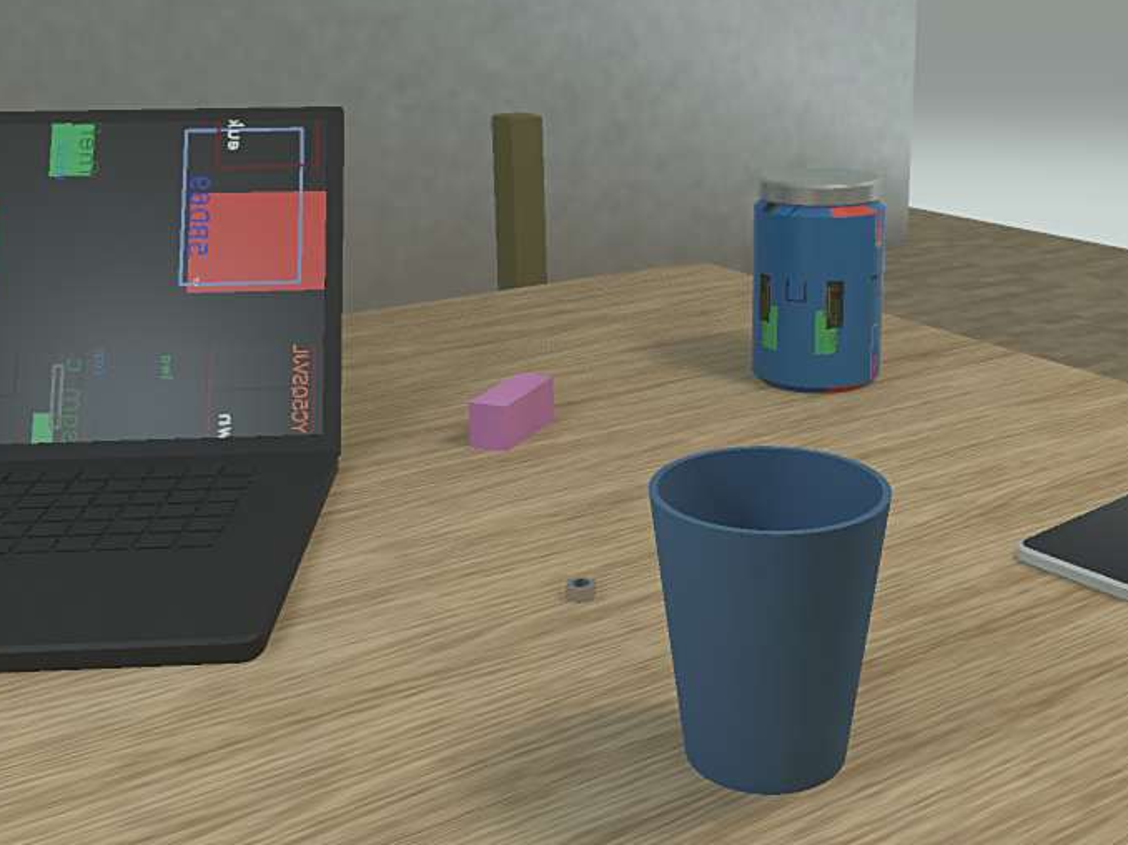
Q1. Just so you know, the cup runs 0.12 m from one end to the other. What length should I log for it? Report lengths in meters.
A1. 0.12 m.

